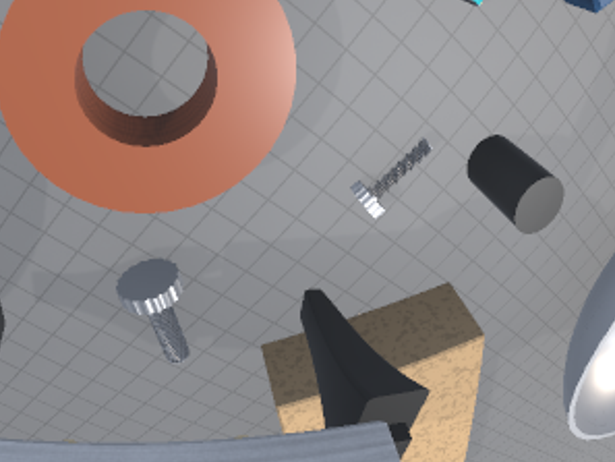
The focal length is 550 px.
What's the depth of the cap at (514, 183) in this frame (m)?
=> ~0.154 meters
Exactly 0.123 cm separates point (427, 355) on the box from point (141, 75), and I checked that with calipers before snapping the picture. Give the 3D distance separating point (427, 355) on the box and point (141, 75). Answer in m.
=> 0.123 cm can't be right. It looks like about 0.123 meters.
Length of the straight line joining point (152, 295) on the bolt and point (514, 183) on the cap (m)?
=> ~0.107 meters
